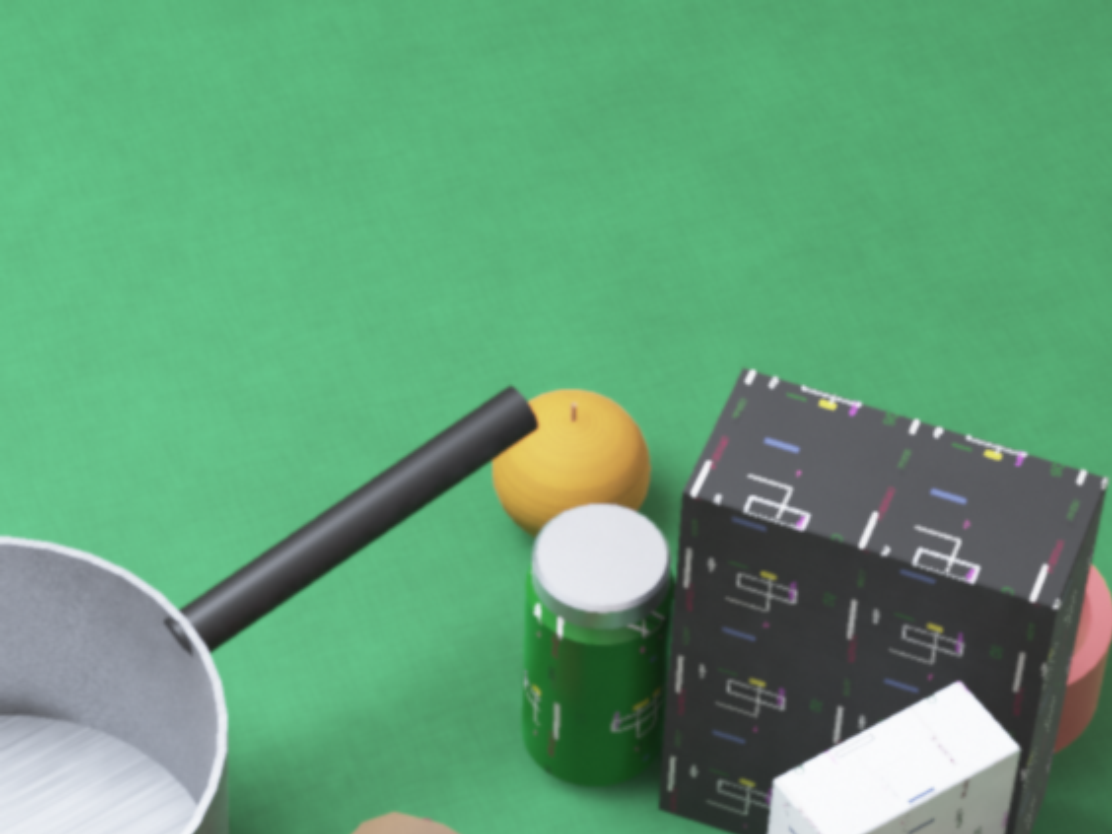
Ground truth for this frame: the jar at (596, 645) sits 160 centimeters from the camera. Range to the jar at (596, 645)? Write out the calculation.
Depth = 160.0 cm (as stated)
No estimate is needed, so the answer is 160.0 cm.
